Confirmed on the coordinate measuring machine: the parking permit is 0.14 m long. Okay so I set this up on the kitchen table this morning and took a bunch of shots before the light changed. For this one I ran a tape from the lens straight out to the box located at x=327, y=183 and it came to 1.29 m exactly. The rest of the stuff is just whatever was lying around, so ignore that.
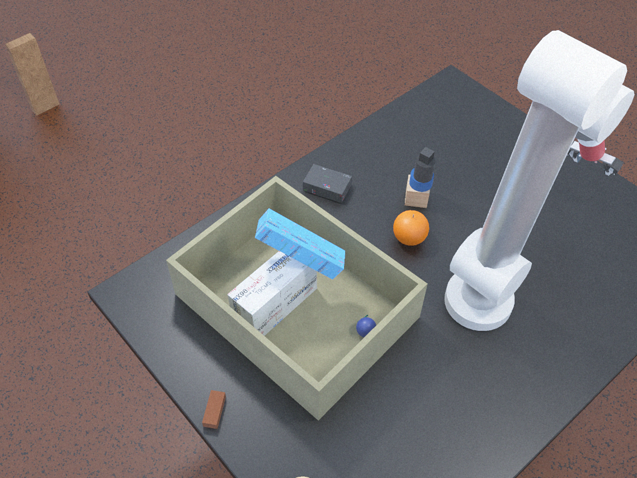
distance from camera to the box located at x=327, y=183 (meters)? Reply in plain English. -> Depth: 1.29 m.
